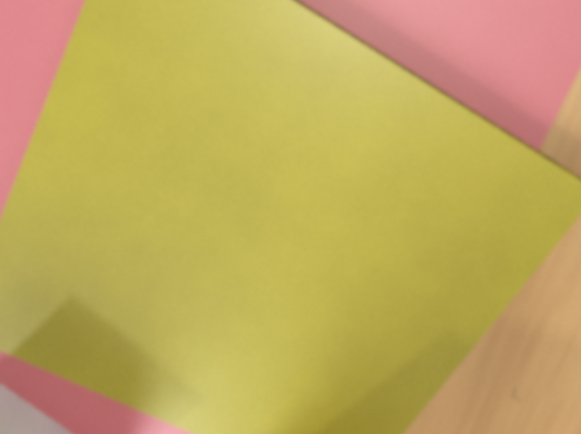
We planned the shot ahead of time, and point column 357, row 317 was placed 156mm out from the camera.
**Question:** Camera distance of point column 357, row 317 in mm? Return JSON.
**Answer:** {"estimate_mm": 156}

